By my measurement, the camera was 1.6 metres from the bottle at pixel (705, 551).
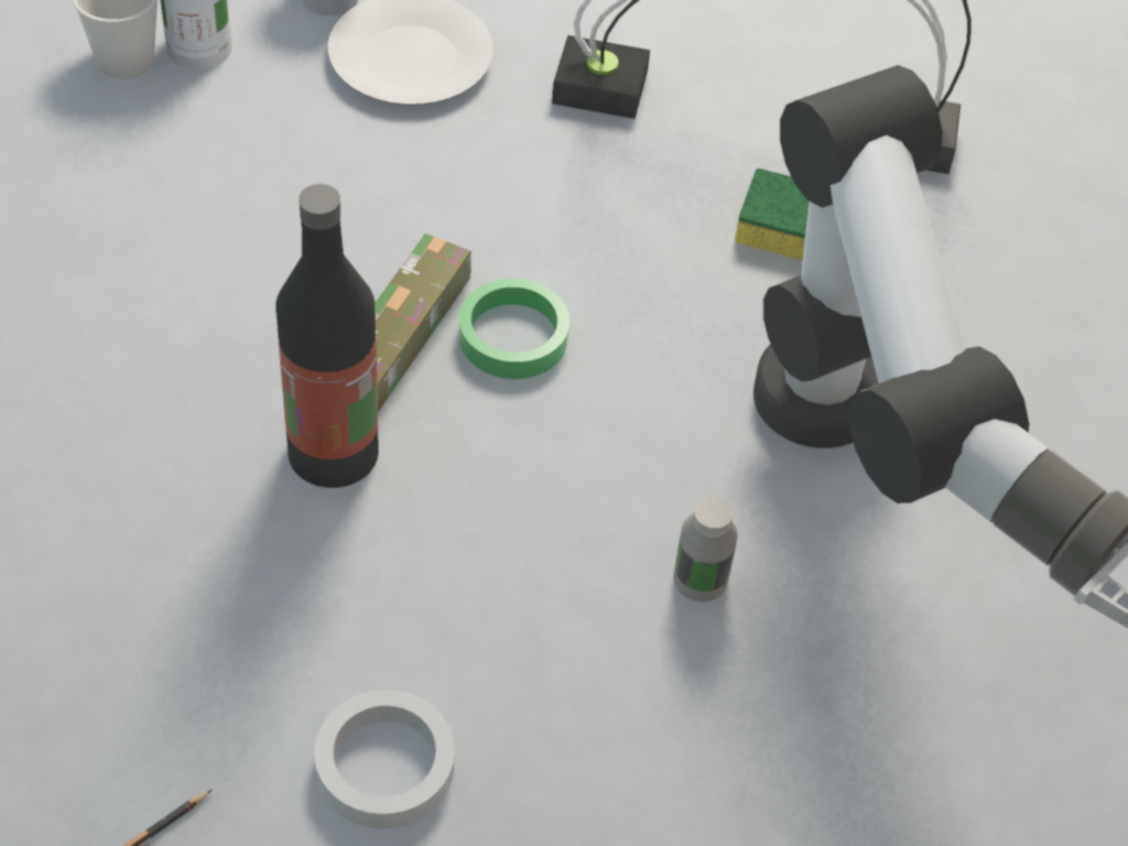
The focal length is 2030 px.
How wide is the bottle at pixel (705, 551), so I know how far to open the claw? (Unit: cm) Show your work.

Distance ≈ 160.0 cm (from the question)
Endpoints: (679, 543), (734, 554)
Span in the image = √((734 - 679)² + (554 - 543)²) = 56 px
Physical span = distance · span in the image / focal length = 160.0 · 56 / 2030 = 4.4 cm
